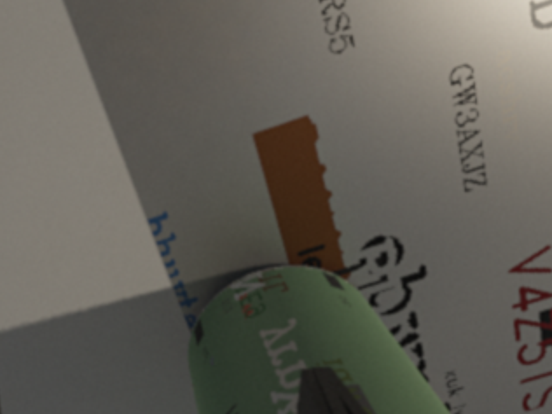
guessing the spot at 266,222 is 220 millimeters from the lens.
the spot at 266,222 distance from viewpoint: 207 millimeters
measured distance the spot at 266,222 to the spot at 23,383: 116 millimeters
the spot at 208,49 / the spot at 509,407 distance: 207 millimeters
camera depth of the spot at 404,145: 209 millimeters
